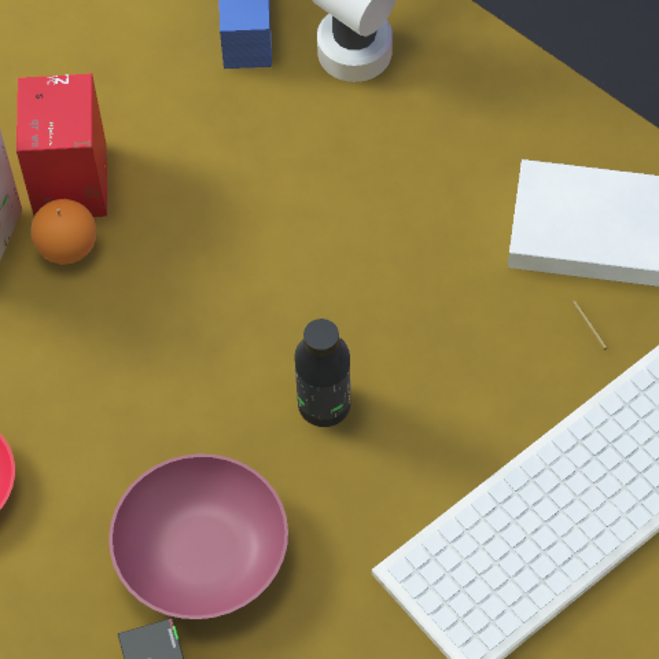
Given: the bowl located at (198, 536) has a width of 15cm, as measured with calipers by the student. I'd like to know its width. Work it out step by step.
True size ≈ 15.0 cm (from the question)
No estimate is needed, so the answer is 15.0 cm.
